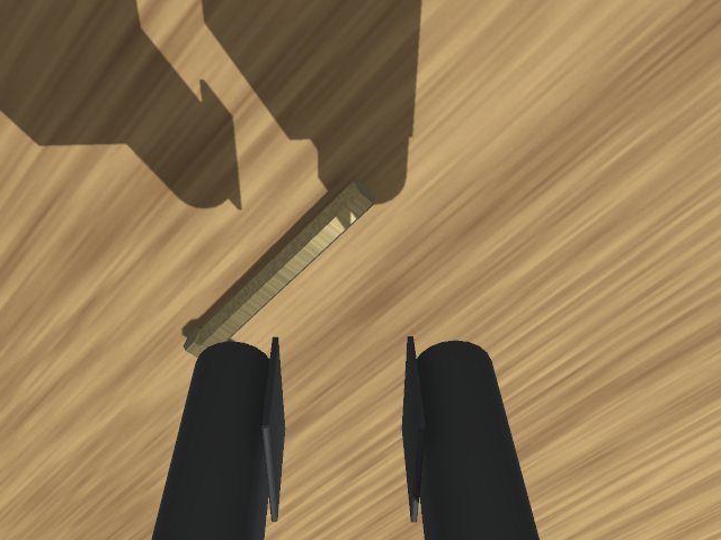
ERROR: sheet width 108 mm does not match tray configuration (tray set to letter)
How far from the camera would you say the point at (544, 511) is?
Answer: 217 mm
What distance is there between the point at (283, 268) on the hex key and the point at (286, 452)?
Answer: 70 mm
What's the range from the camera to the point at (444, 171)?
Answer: 145 mm
